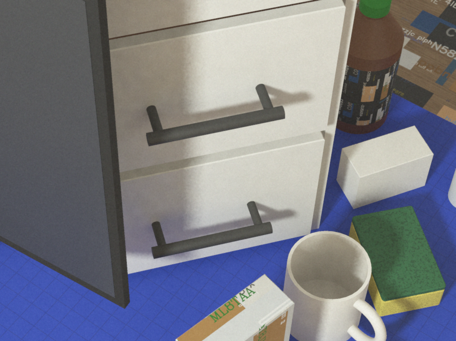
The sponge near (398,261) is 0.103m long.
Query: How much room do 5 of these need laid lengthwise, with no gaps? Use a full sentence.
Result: That comes to 0.515m.
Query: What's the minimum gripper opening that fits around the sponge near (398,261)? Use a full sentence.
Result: The width across the sponge near (398,261) works out to 0.063m.
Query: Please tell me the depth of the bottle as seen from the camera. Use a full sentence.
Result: The distance from the camera to the bottle is 1.135m.
